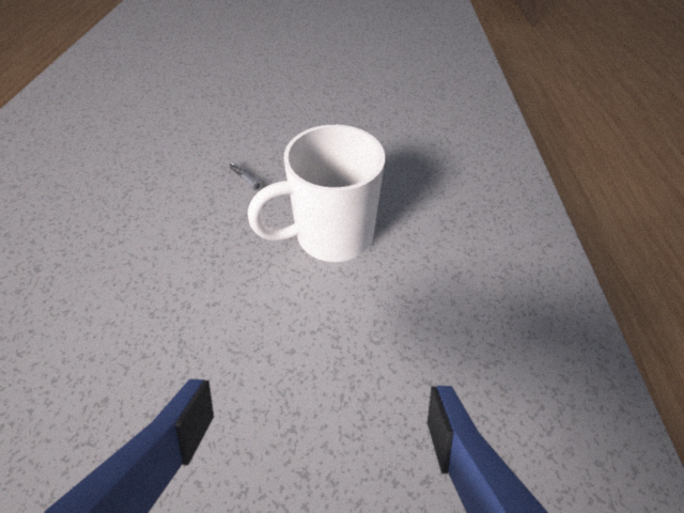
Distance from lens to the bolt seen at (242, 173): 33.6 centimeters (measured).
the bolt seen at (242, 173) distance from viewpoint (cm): 33.6
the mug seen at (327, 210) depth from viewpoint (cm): 23
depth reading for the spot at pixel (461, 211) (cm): 32.2
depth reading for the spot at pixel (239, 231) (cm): 30.5
